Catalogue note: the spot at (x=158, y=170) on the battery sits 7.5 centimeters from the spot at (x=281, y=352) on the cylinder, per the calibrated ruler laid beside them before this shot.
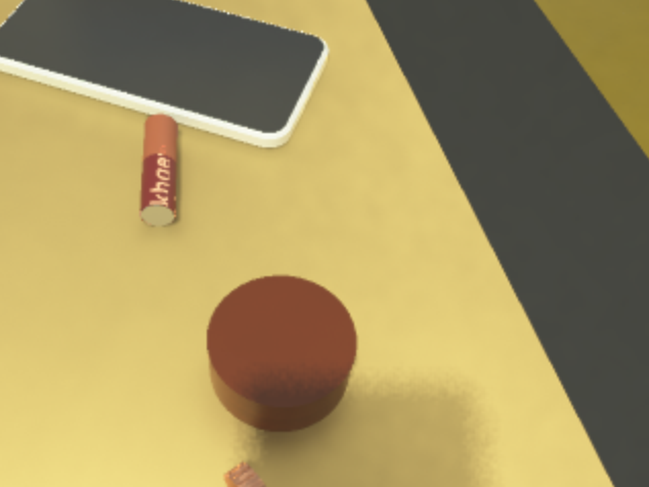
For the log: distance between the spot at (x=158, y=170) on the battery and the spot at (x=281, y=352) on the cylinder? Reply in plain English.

The segment joining the spot at (x=158, y=170) on the battery and the spot at (x=281, y=352) on the cylinder has a length of 7.5 centimeters.

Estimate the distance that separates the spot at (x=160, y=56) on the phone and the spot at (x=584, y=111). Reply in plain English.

Between the spot at (x=160, y=56) on the phone and the spot at (x=584, y=111), the distance is 15.2 centimeters.

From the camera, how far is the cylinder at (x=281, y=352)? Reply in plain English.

The distance between the lens and the cylinder at (x=281, y=352) is 17.3 centimeters.

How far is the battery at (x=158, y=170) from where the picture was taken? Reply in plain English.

The battery at (x=158, y=170) is at a depth of 21.2 centimeters.

